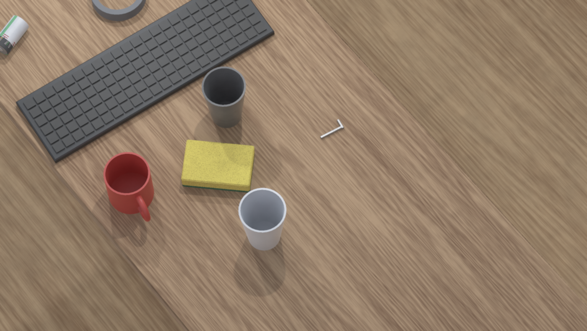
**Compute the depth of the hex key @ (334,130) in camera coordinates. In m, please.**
3.27

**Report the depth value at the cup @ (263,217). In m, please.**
3.2

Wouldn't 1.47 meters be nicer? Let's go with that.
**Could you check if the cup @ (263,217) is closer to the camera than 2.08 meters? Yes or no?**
No.

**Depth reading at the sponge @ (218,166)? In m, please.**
3.22

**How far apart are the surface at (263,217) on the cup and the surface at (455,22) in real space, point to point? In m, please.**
1.33

